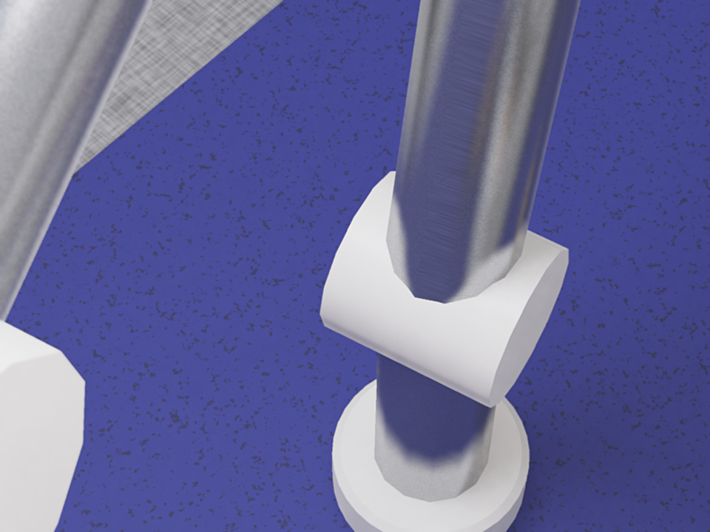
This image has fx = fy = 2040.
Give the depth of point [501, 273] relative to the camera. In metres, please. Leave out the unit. 0.834
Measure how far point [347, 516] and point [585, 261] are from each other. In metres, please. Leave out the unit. 0.203
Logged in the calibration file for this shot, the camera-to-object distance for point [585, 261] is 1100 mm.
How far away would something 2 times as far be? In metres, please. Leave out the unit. 2.2
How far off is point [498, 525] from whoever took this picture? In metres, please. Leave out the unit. 0.997
